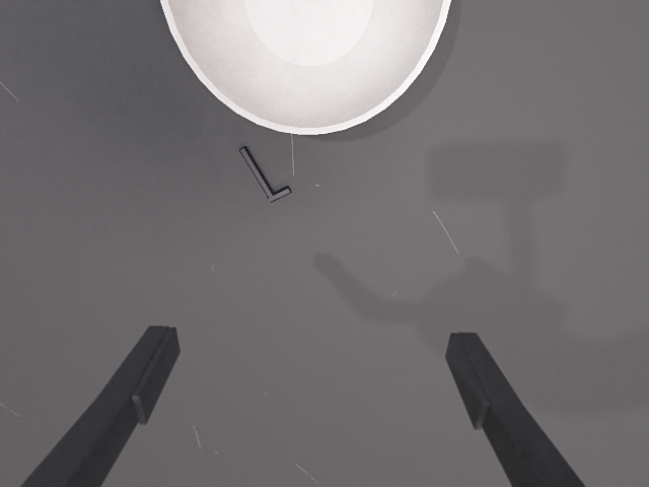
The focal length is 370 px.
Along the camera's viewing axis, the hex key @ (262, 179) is 220 millimeters out.
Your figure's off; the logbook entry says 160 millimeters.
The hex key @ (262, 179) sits 160 millimeters from the camera.
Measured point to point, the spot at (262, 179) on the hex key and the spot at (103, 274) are 97 millimeters apart.
